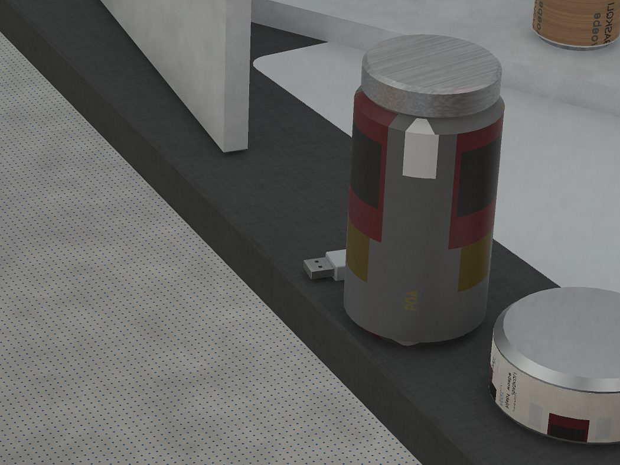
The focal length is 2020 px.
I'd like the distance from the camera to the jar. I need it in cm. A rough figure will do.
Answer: 89 centimetres
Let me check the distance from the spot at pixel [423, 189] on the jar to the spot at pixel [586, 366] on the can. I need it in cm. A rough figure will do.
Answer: 11 centimetres
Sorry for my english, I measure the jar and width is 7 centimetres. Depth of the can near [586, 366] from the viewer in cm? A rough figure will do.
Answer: 91 centimetres
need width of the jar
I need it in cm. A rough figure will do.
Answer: 7 centimetres
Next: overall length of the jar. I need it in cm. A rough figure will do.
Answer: 15 centimetres
